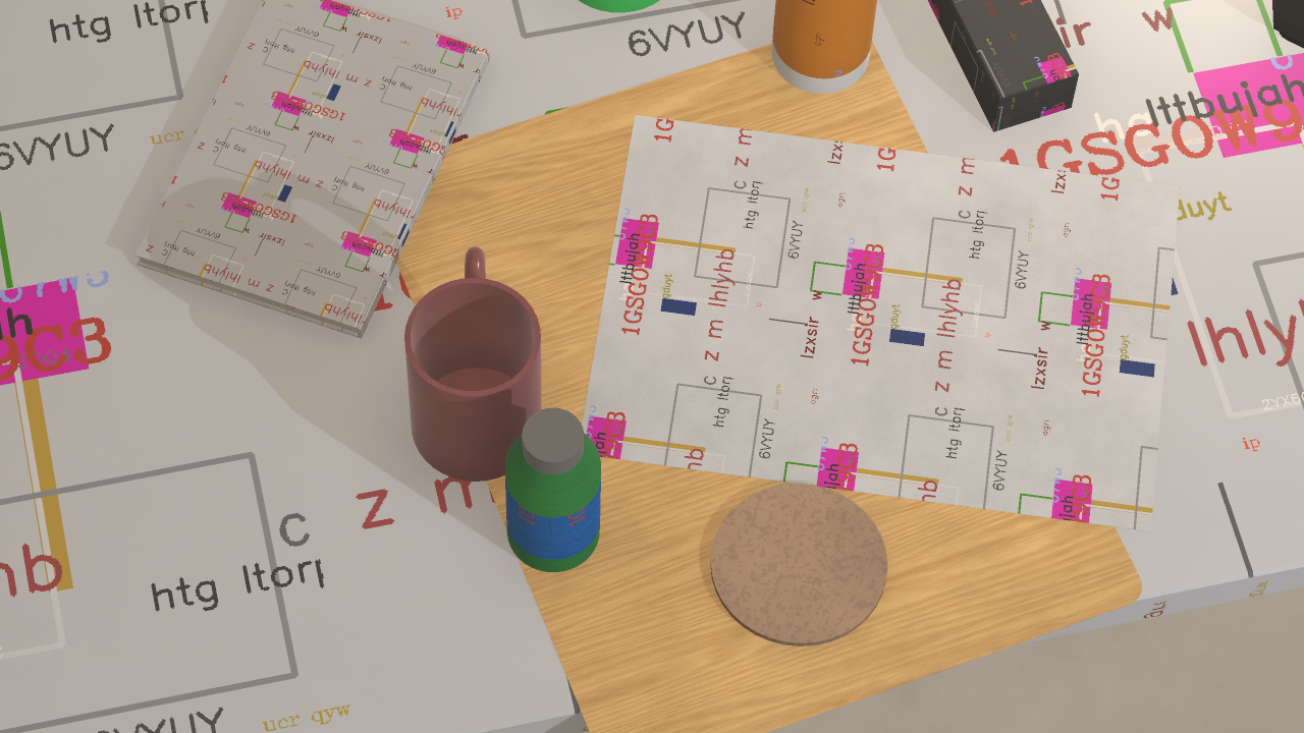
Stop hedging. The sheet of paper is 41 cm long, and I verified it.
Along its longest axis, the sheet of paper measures 41 cm.
